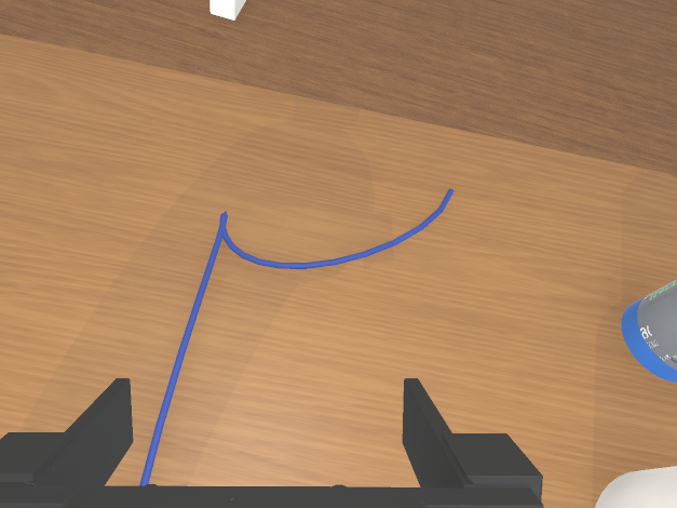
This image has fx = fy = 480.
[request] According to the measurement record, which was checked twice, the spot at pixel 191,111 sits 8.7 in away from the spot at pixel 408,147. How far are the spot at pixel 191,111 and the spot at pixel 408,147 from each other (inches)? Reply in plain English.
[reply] The direct distance between the spot at pixel 191,111 and the spot at pixel 408,147 works out to 8.7 in.
